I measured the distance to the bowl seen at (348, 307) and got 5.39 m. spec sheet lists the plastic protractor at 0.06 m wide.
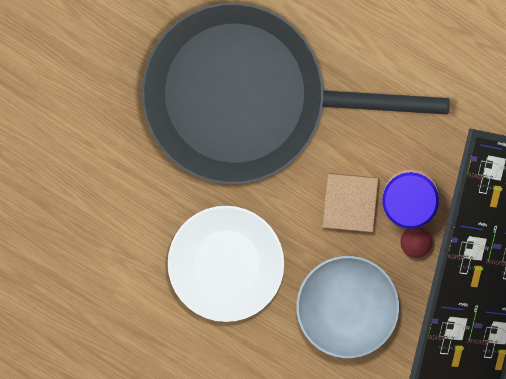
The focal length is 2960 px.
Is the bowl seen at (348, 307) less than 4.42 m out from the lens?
No.

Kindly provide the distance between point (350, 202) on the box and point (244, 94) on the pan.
0.28 m.

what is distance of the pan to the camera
5.37 m.

